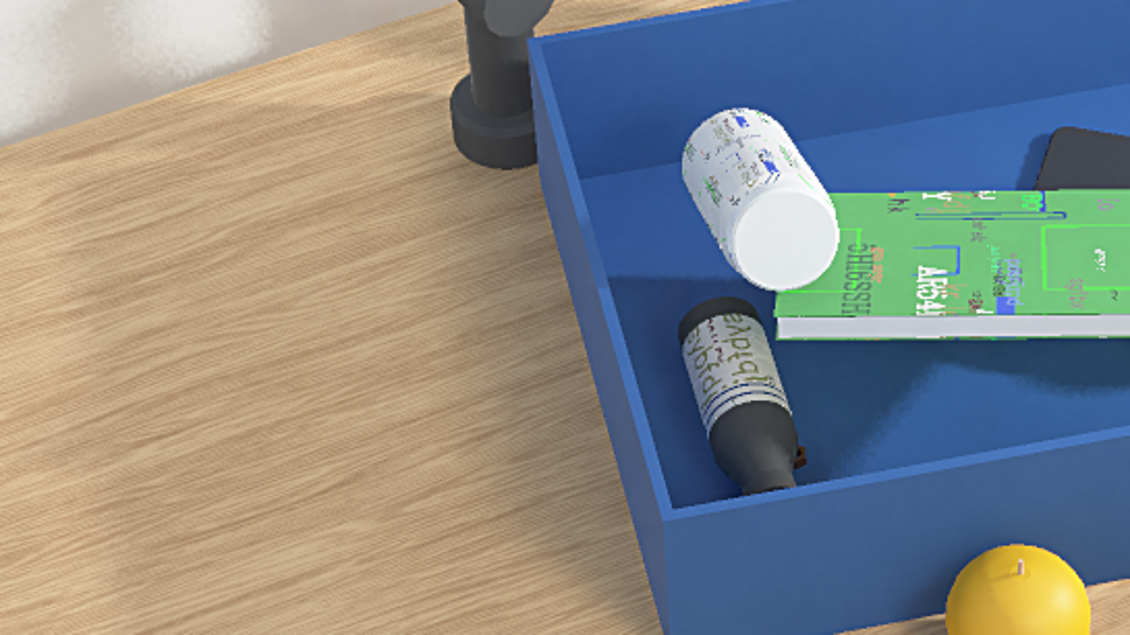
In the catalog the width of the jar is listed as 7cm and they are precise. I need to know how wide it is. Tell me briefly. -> That's given as 7cm.
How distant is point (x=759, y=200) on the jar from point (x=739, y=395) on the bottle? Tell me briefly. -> 13cm
